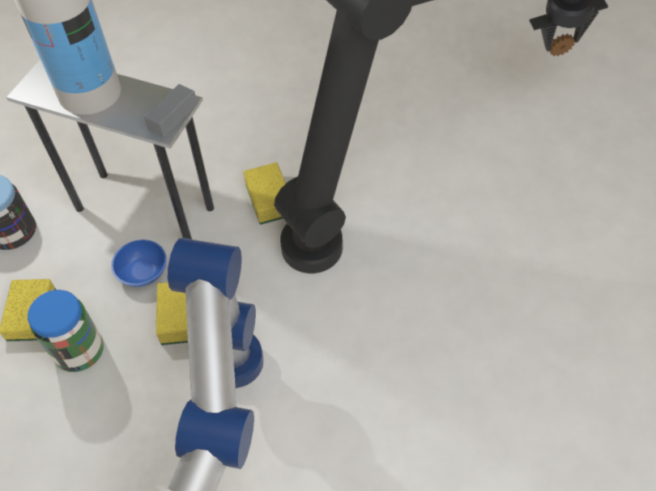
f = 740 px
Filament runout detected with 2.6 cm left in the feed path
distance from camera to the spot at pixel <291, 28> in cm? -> ~153.4 cm
